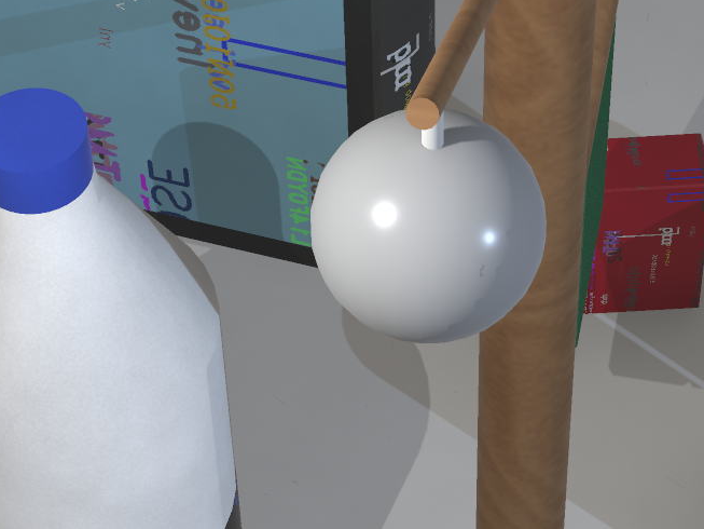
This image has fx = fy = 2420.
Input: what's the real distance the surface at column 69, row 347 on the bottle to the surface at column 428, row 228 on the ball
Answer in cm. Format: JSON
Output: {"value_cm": 26.4}
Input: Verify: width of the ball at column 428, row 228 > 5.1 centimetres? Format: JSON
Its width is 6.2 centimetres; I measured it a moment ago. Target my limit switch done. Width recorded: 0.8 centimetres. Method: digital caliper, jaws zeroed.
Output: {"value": true}
